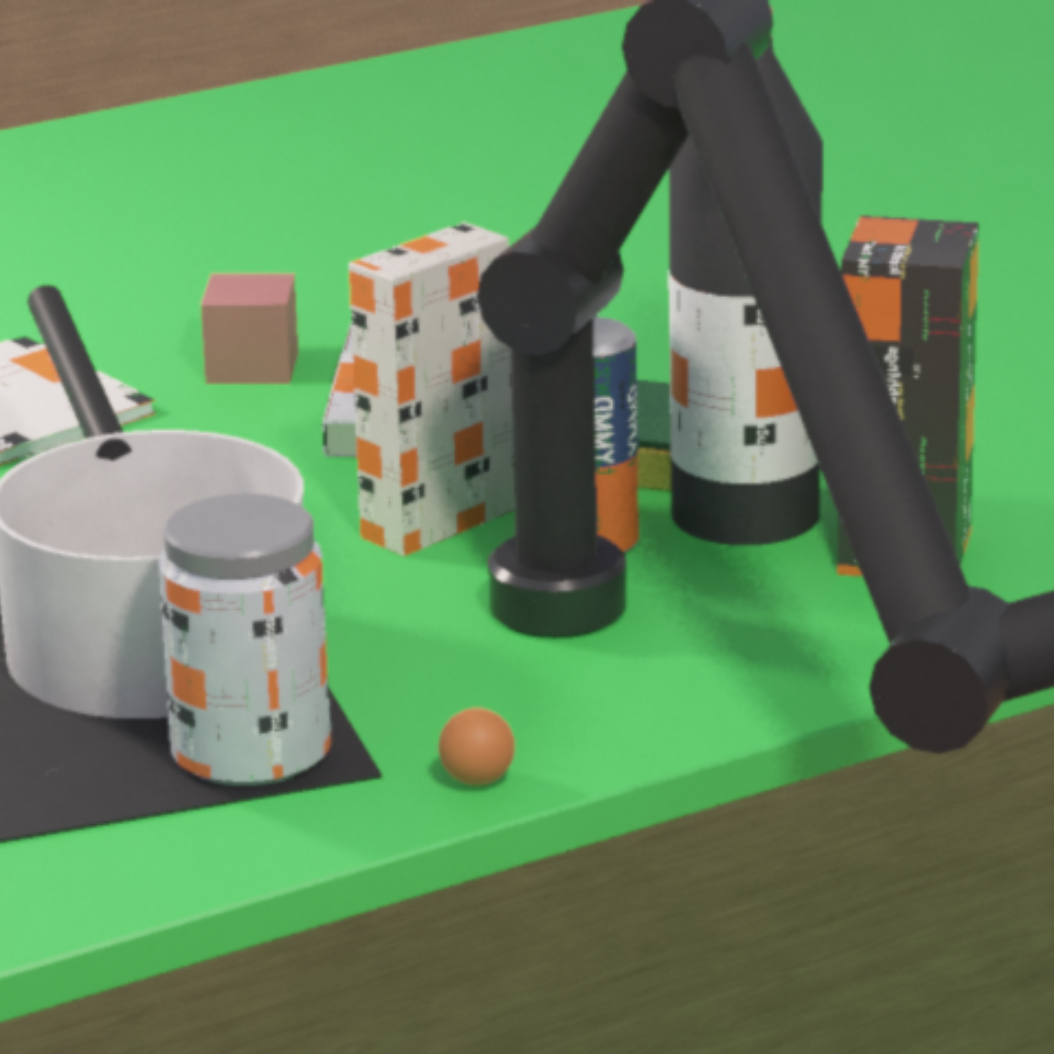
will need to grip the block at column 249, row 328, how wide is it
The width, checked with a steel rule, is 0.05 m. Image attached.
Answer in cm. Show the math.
True size = 5.0 cm, as given
So the width is 5.0 cm.
